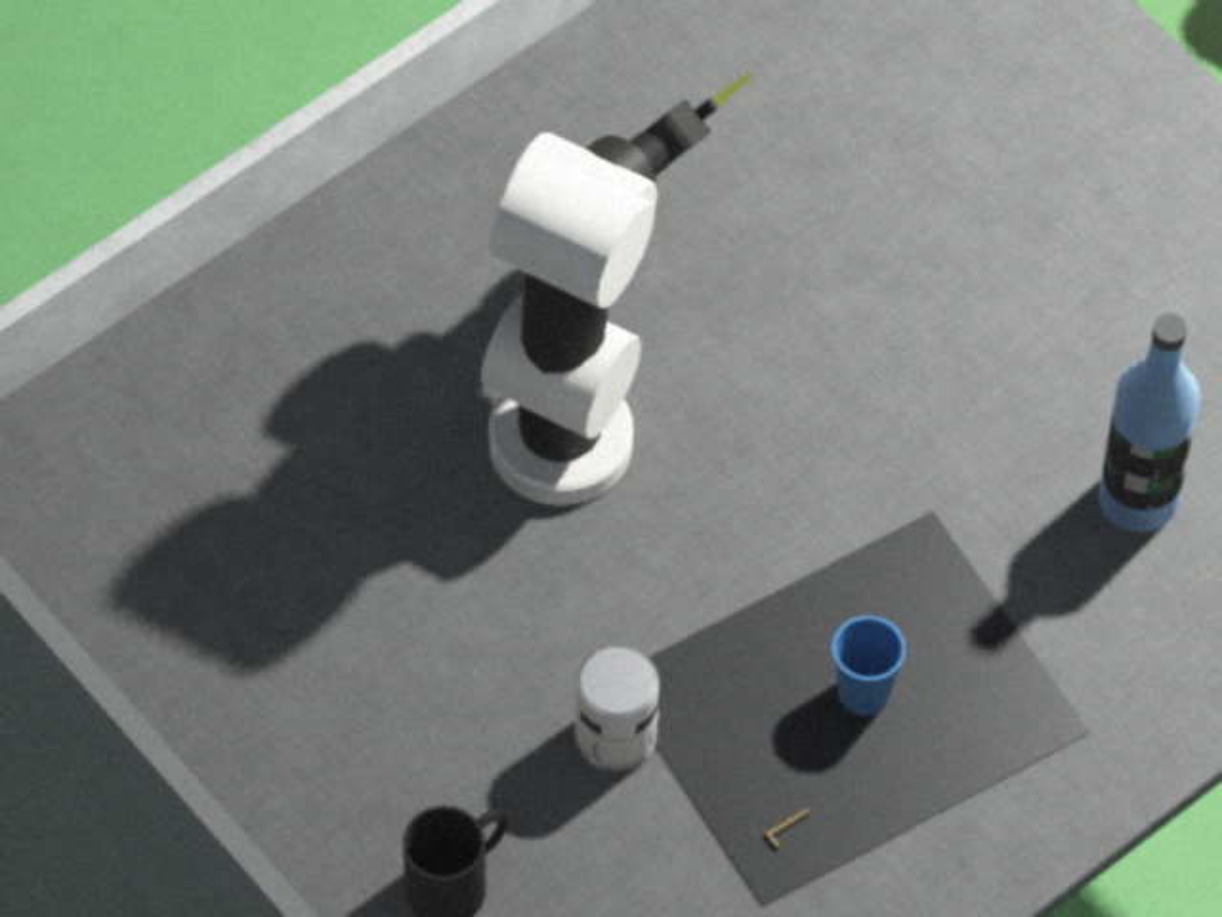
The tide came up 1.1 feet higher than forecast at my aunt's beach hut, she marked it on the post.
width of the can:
0.2 feet
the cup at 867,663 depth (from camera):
16.6 feet
